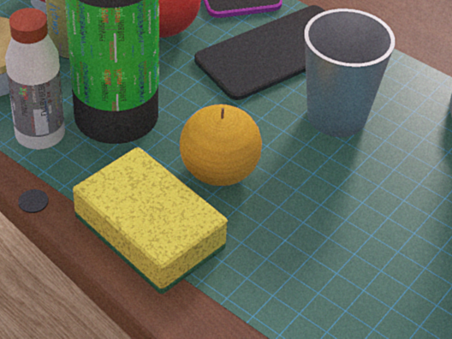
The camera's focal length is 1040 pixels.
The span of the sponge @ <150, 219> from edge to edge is 0.08 m.
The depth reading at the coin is 0.85 m.
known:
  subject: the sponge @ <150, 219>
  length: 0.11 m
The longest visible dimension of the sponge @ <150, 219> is 0.11 m.
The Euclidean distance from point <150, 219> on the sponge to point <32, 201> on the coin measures 0.11 m.
